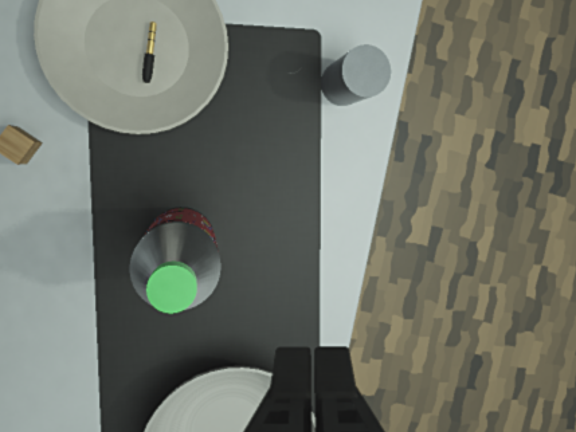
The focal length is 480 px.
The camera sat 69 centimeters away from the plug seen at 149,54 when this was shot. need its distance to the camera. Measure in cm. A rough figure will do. 69
